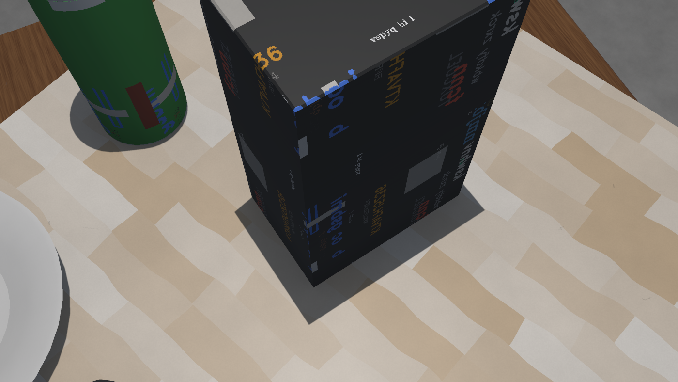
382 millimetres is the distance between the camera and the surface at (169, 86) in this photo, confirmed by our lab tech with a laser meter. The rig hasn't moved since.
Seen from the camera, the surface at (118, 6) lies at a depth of 310 millimetres.
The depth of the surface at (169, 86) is 382 millimetres.
